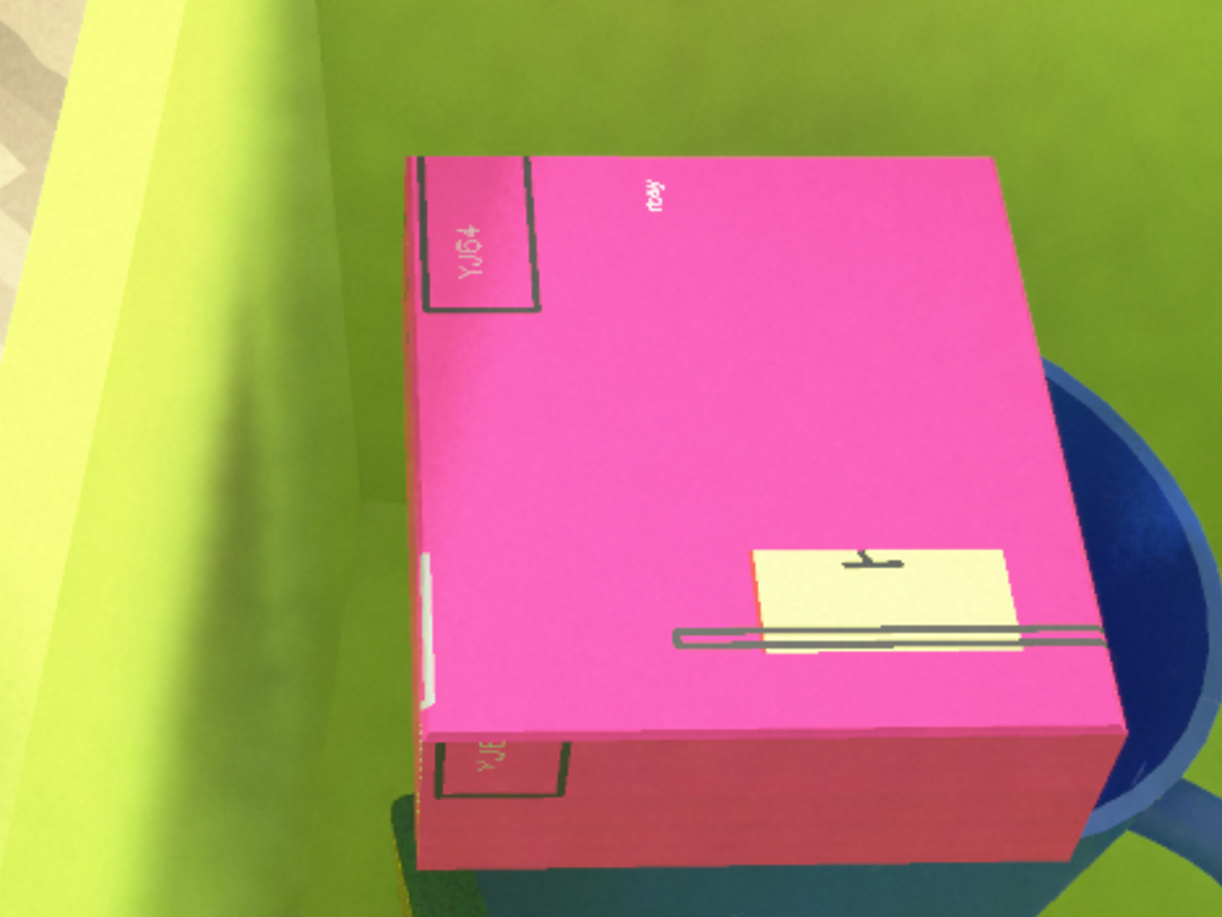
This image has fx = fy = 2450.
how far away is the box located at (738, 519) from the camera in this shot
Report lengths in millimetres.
Approx. 285 millimeters.
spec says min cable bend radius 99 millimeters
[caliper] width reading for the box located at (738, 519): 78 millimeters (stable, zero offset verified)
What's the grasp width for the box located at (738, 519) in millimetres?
78 millimeters.
